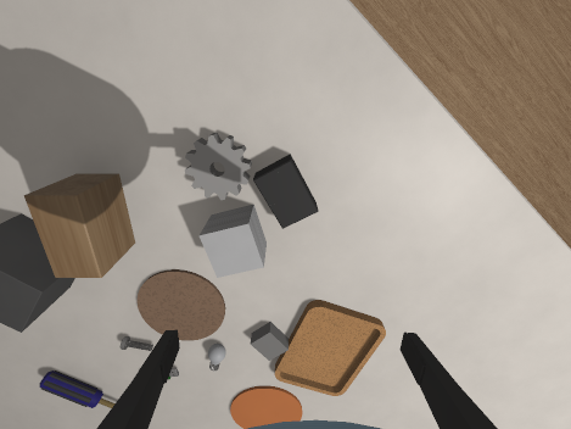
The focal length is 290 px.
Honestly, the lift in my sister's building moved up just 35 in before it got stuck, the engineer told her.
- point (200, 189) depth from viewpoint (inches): 11
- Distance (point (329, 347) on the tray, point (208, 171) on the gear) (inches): 10
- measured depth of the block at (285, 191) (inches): 10
